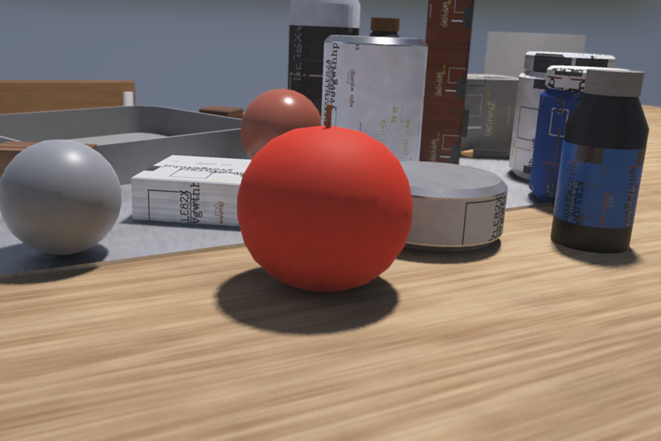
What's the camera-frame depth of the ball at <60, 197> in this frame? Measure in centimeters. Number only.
31
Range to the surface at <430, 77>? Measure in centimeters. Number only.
53
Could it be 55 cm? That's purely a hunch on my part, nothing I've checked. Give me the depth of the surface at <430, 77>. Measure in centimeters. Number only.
53
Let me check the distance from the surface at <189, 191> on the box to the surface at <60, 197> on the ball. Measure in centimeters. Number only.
9
